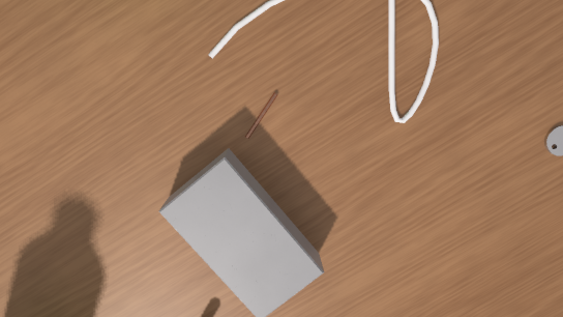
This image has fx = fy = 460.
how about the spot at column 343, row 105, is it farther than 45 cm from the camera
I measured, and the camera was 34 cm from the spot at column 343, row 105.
No
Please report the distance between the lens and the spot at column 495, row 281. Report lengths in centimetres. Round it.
37 cm.
